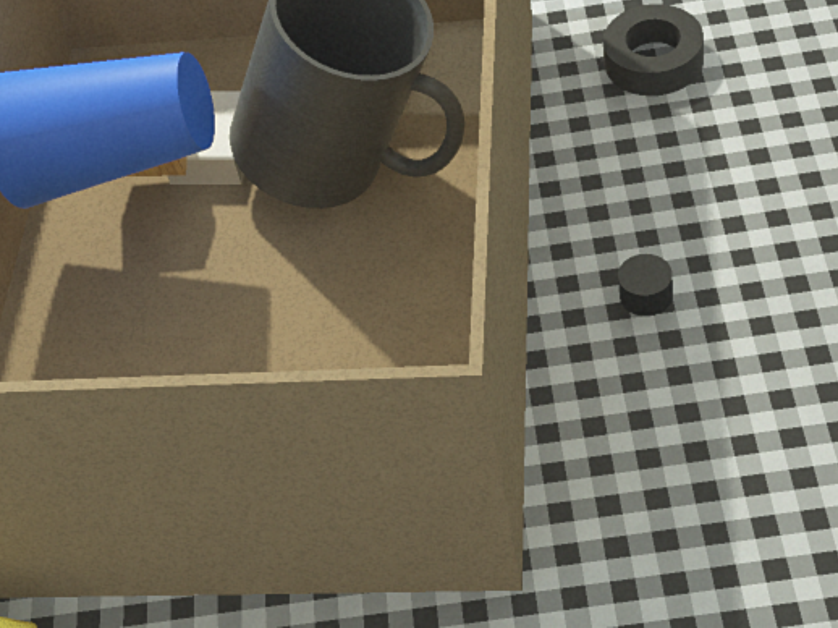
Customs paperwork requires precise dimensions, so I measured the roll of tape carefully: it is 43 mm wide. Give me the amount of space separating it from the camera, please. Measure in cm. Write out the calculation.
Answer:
Real span = 4.3 cm (given)
Edge pixels: (604, 49), (702, 49)
Span in pixels = 702 − 604 = 98 px
Focal length ≈ 1760 px
Distance from the camera = focal length × real span / span in pixels = 1760 × 4.3 / 98 = 77.2 cm
